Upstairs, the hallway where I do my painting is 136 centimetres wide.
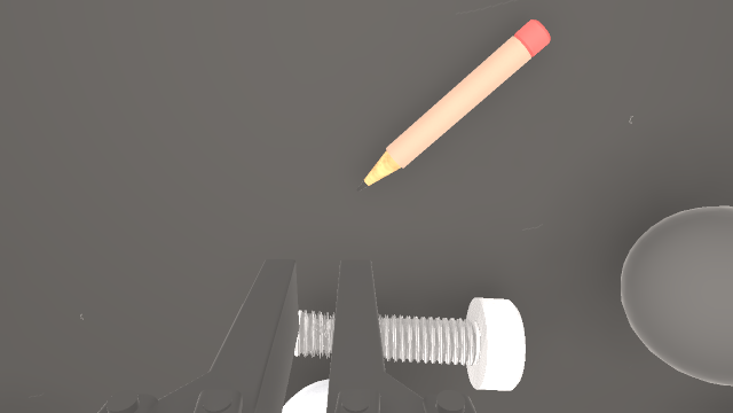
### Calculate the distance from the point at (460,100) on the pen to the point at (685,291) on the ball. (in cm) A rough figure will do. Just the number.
10

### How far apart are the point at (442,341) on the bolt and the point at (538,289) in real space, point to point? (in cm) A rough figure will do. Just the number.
5

